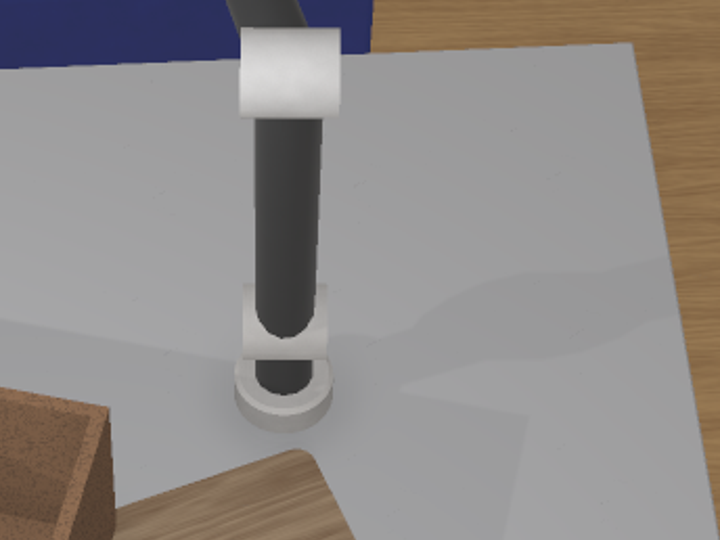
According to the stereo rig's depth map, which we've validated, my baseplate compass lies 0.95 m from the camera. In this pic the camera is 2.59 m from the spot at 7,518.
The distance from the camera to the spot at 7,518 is 2.59 m.
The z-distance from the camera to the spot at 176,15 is 3.54 m.
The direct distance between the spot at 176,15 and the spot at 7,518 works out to 1.07 m.
